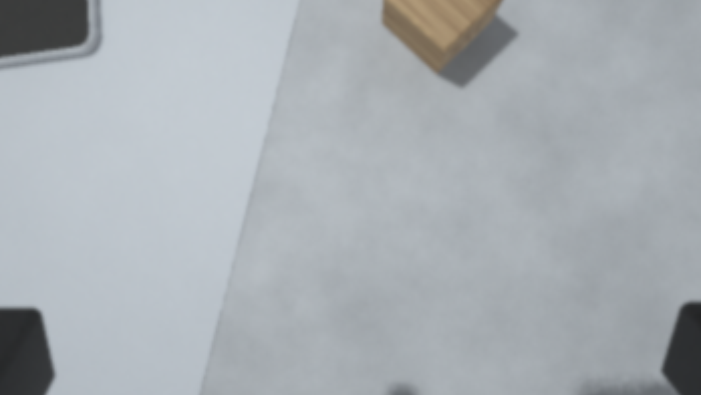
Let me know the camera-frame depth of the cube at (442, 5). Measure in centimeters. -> 26.1cm.
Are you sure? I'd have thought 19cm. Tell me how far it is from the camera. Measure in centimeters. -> 26.1cm.
